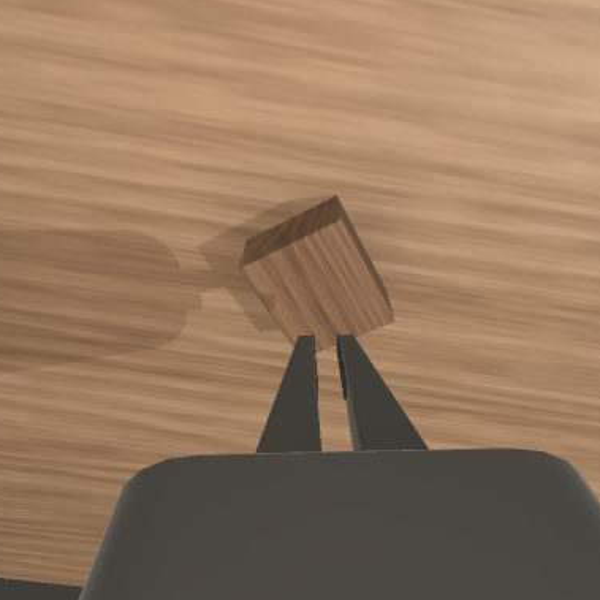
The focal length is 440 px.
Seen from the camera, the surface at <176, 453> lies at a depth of 28.1cm.
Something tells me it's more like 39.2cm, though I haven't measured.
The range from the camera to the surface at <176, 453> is 28.1cm.
